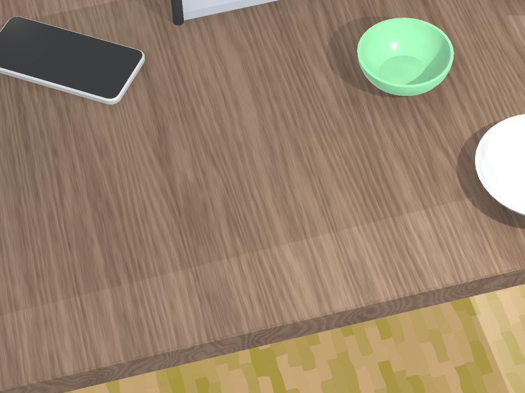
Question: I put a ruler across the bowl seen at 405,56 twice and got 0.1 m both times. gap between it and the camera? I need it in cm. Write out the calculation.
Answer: Physical span ≈ 10.0 cm (as stated)
Opposite edges: (357, 56), (453, 56)
Span in pixels = 453 − 357 = 96 px
Focal length ≈ 1400 px
Distance from the camera = focal length × physical span / span in pixels = 1400 × 10.0 / 96 = 145.8 cm
